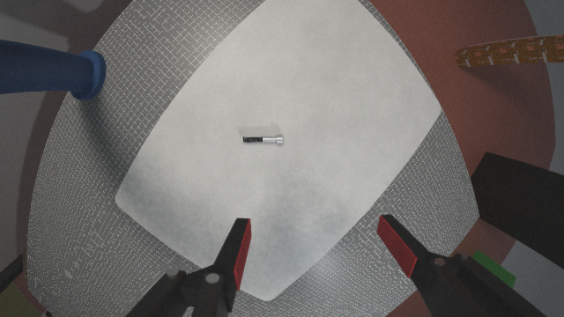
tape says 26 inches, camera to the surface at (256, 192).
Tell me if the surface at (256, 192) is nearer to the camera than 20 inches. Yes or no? no
